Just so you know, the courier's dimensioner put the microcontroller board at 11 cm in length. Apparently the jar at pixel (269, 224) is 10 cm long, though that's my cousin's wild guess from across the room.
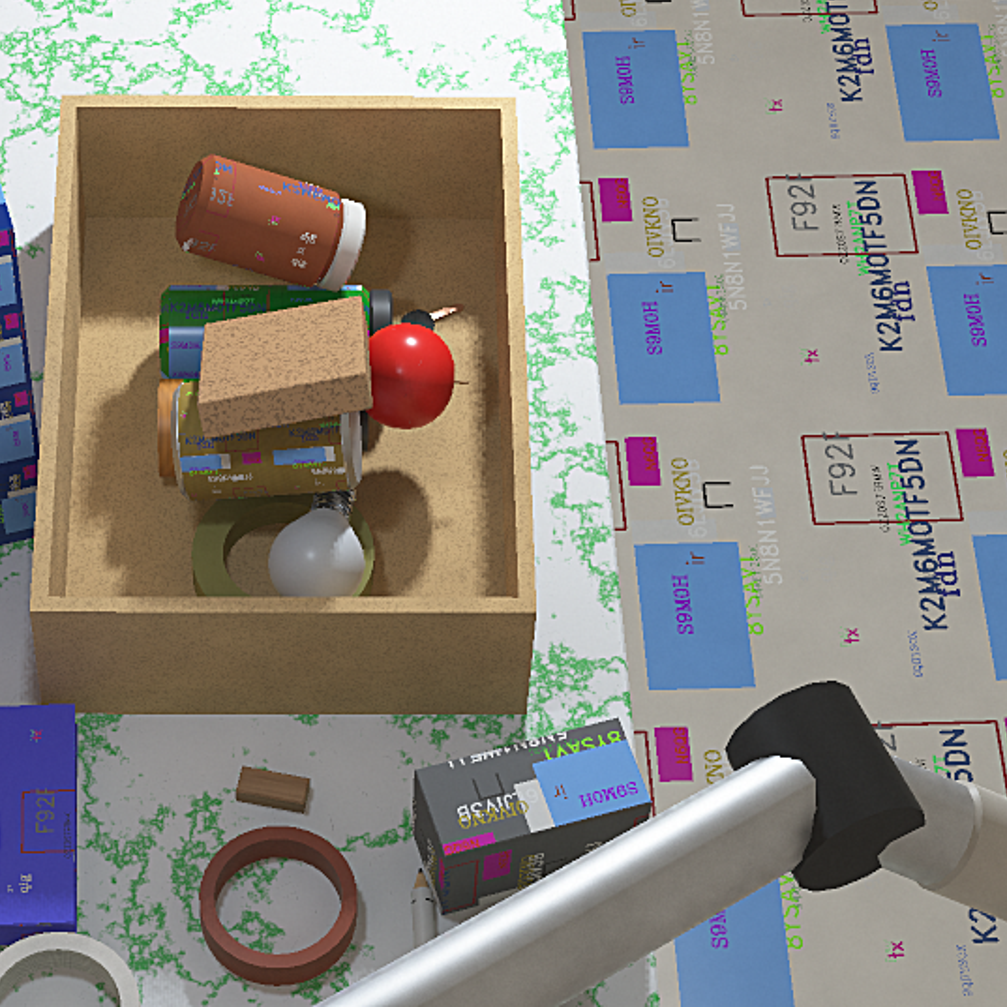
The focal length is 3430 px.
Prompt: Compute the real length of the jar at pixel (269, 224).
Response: About 12 cm.

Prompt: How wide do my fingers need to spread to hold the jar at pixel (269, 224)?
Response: Around 6 cm, I'd say.

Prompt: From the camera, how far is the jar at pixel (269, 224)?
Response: I'd estimate 218 cm.

